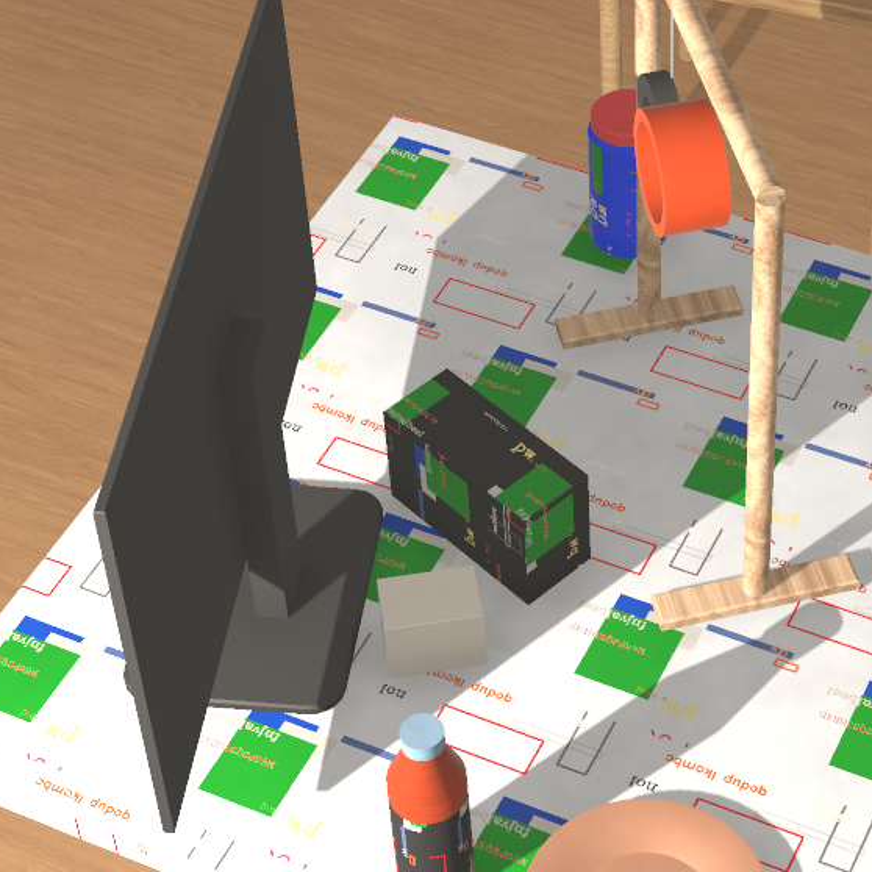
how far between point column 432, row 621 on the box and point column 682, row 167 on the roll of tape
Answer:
0.39m
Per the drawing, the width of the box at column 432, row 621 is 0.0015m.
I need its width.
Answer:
It looks closer to 0.07m, so I'd double-check that 0.0015m.
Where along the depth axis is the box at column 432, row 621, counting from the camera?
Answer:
1.98m
